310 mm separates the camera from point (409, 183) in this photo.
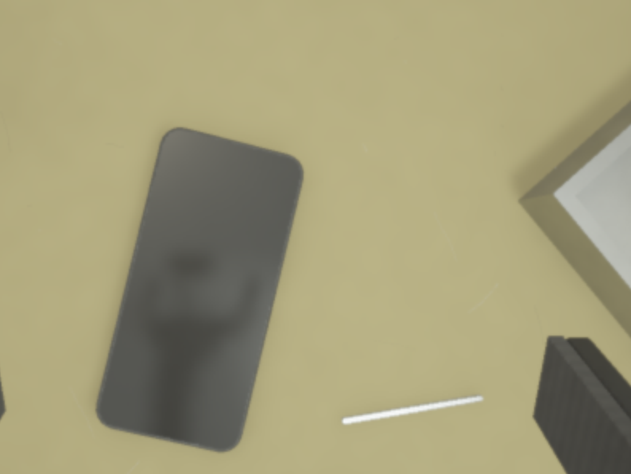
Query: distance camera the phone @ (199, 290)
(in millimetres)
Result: The depth is 285 mm.
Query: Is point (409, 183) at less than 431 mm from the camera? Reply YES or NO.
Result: YES
